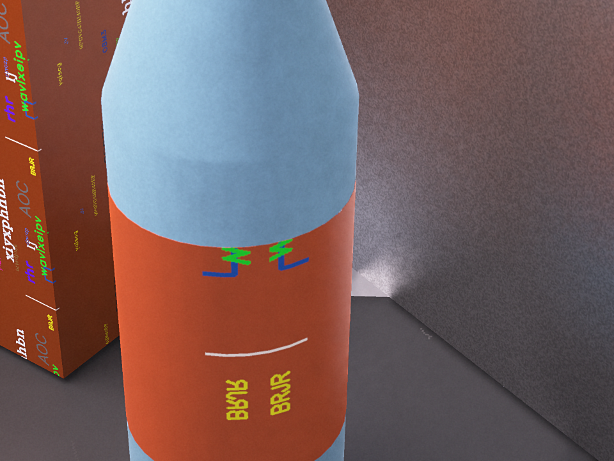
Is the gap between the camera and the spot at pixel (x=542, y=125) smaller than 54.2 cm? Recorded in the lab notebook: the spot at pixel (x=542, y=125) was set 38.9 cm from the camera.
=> yep
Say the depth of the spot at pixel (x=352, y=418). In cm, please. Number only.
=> 43.6
